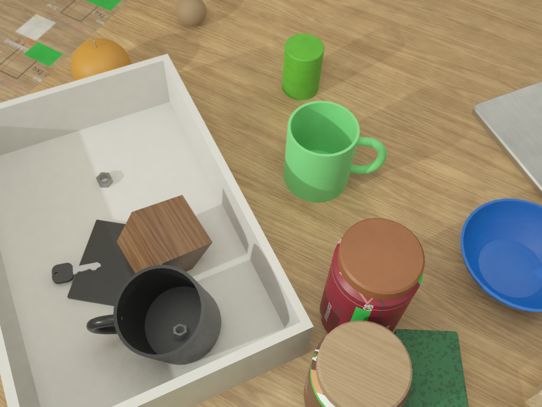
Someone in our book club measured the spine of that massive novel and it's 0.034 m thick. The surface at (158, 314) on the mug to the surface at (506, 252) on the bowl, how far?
0.386 m.
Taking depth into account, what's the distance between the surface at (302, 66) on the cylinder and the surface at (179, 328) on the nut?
0.351 m.
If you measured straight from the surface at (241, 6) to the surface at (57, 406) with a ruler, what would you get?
0.604 m.
